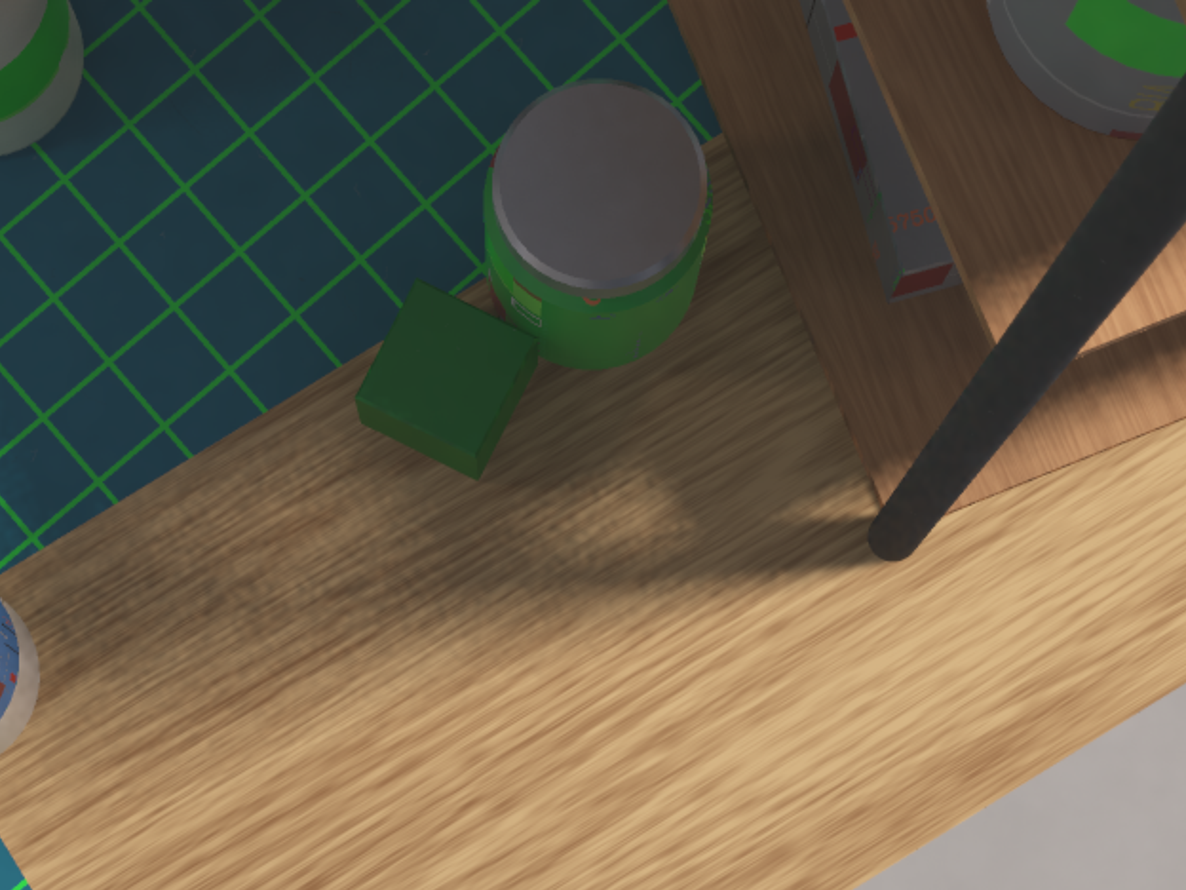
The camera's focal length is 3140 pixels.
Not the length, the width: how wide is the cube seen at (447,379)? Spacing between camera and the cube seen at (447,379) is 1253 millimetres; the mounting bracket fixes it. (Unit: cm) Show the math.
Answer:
Distance from the camera = 125.3 cm (given)
Opposite edges: (382, 346), (511, 411)
Span in the image = √((511 − 382)² + (411 − 346)²) = 144 px
Physical span = distance from the camera × span in the image / focal length = 125.3 × 144 / 3140 = 5.7 cm
